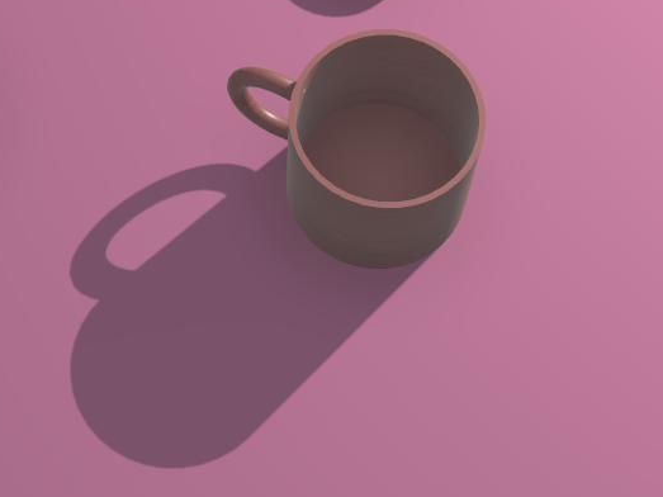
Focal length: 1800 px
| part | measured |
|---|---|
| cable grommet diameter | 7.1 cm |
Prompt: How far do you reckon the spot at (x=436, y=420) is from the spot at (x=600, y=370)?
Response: 8.4 cm

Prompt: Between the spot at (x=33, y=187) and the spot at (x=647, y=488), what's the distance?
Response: 33.6 cm

